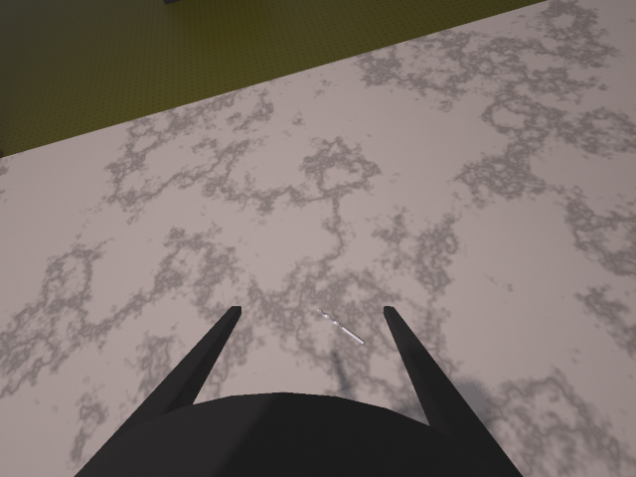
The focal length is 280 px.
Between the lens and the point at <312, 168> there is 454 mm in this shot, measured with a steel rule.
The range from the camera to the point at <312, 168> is 454 mm.
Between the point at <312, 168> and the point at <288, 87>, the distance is 209 mm.
